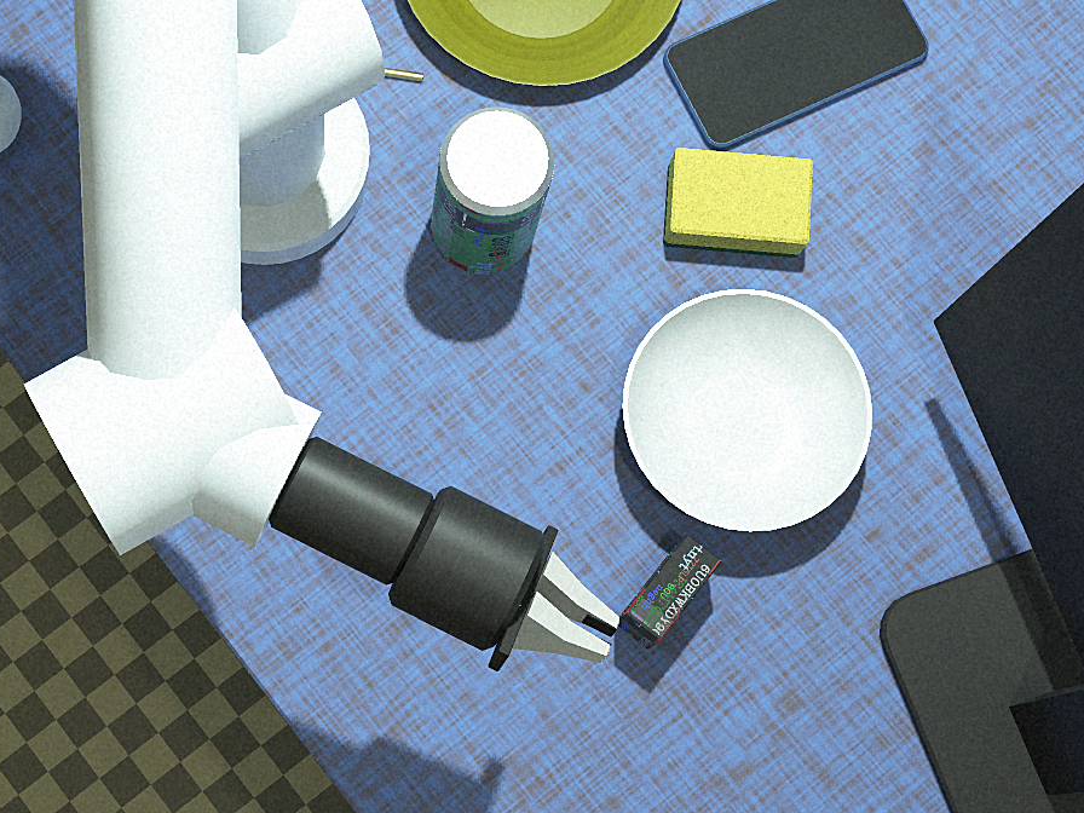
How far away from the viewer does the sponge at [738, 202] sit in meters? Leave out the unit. 1.21
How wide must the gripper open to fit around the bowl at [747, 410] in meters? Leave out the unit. 0.15
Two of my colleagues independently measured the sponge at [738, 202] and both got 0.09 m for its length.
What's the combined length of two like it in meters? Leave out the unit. 0.18
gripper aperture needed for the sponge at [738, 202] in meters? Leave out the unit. 0.06
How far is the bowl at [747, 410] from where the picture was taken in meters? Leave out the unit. 1.22
